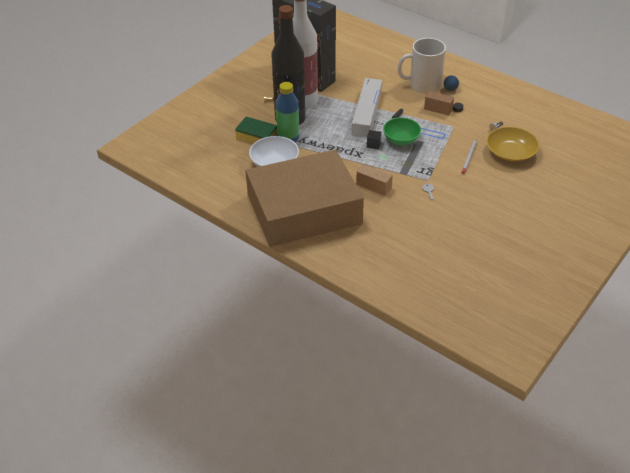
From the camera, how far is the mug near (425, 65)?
About 208 centimeters
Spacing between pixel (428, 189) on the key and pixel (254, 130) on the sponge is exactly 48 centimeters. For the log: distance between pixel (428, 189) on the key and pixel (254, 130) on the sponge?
48 centimeters
